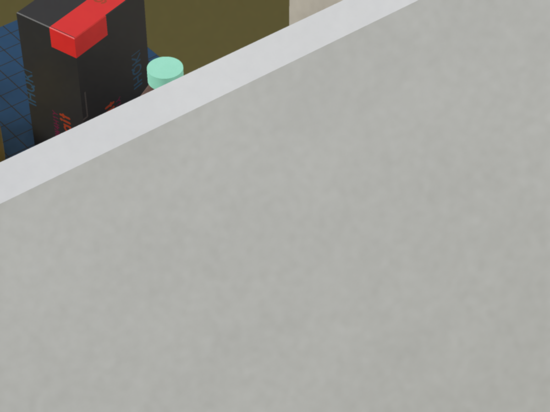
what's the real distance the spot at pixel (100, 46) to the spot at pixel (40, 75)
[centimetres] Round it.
6 centimeters
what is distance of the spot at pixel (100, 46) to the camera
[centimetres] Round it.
133 centimeters
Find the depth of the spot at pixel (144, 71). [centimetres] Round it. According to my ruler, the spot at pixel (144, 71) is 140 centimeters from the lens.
140 centimeters
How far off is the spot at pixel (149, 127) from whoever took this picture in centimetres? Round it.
59 centimeters
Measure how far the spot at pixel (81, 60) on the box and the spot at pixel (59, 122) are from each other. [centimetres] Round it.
9 centimeters
